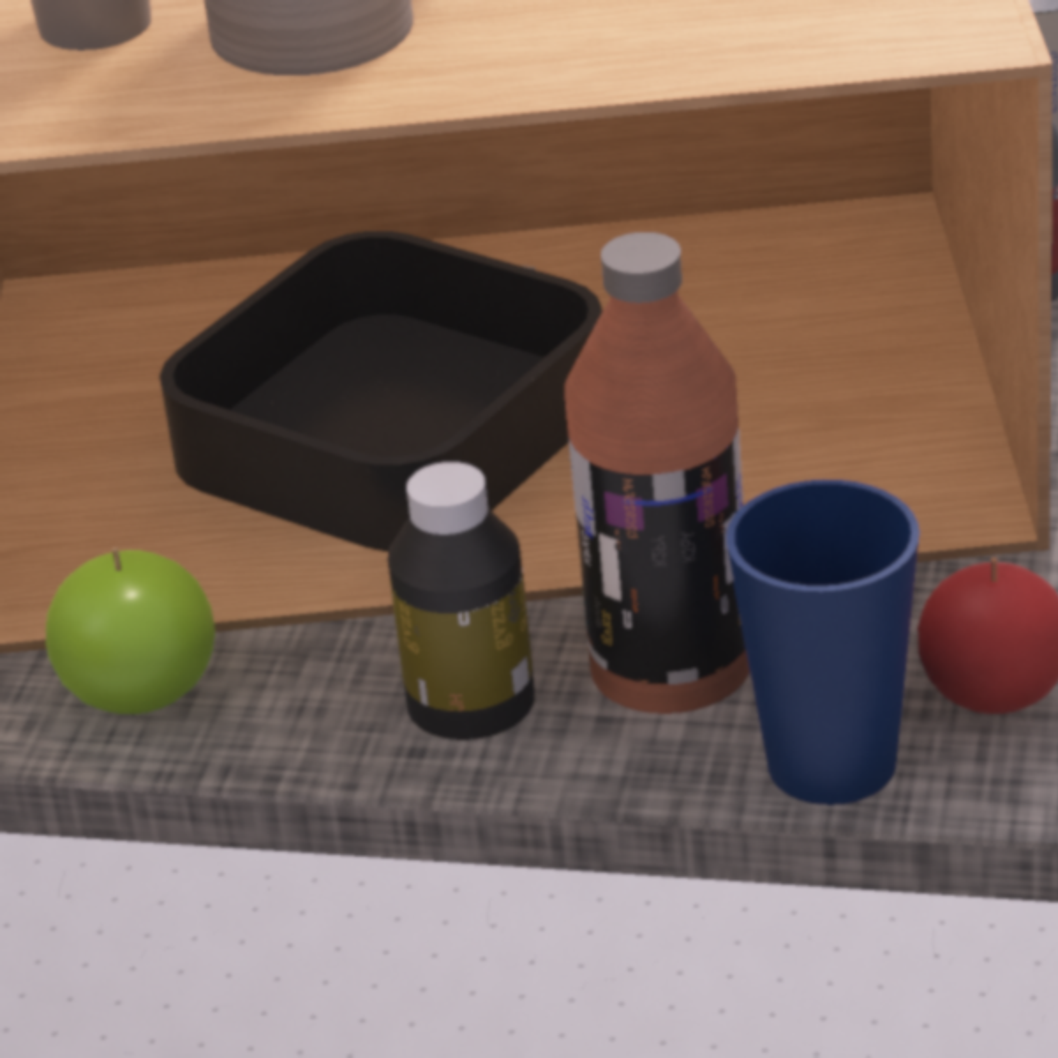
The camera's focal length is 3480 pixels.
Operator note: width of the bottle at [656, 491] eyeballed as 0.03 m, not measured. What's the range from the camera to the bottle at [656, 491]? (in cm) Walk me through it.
Actual size ≈ 6.5 cm
Endpoints: (573, 478), (741, 468)
Apparent size = √((741 − 573)² + (478 − 468)²) = 168 px
Distance from the camera = focal length × actual size / apparent size = 3480 × 6.5 / 168 = 134.6 cm
